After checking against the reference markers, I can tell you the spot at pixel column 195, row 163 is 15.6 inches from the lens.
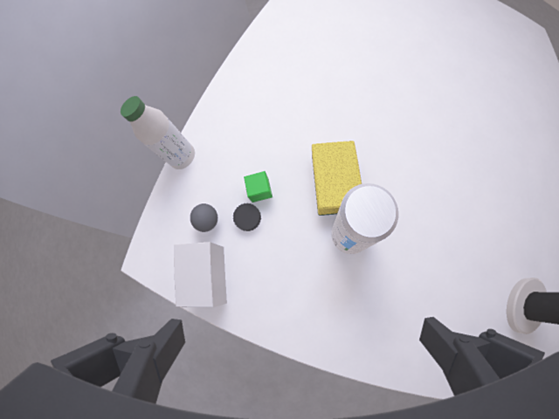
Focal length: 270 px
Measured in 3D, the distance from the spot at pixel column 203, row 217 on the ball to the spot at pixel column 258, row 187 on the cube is 3.2 inches.
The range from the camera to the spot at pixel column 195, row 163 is 15.6 inches.
